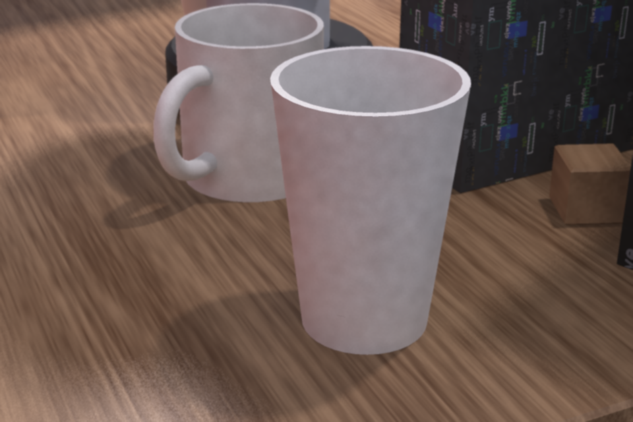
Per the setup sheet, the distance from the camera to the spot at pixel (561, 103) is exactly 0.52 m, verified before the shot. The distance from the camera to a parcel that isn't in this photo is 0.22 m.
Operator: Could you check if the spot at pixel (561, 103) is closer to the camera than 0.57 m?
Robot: Yes
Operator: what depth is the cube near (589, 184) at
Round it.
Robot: The camera is 0.47 m from the cube near (589, 184).
